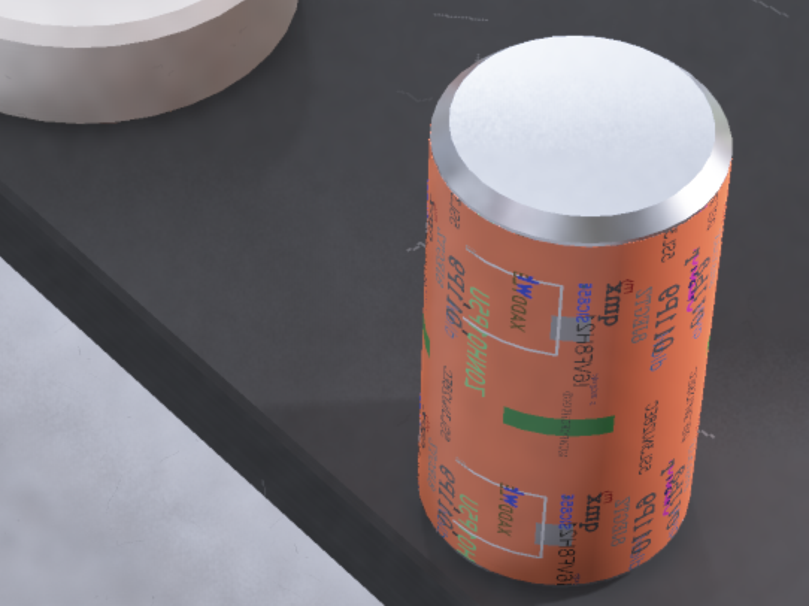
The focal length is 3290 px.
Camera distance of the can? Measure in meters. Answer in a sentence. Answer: Along the camera's viewing axis, the can is 0.709 meters out.
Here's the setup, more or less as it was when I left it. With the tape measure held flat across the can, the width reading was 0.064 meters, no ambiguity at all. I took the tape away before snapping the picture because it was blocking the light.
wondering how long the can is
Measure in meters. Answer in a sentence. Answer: Along its longest axis, the can measures 0.132 meters.
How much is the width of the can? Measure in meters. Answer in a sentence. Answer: Edge to edge, the can spans 0.064 meters.
